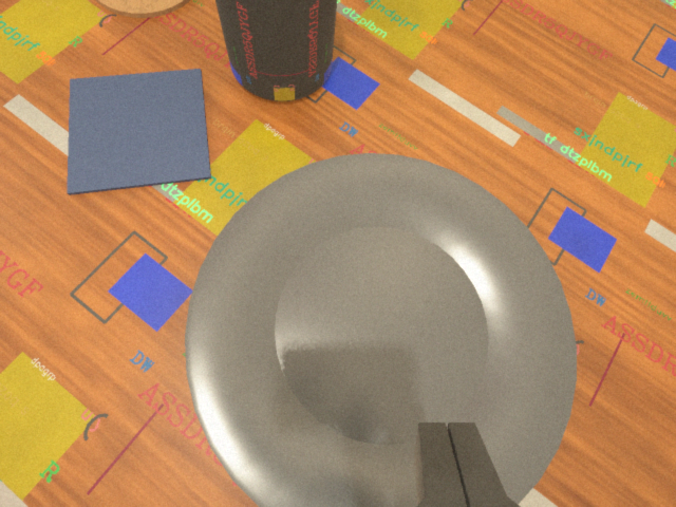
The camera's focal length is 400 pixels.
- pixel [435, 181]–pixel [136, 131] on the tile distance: 20.1 centimetres
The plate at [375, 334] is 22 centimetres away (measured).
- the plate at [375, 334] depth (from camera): 22 centimetres
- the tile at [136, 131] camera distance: 24.8 centimetres
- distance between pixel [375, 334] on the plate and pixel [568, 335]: 10.4 centimetres
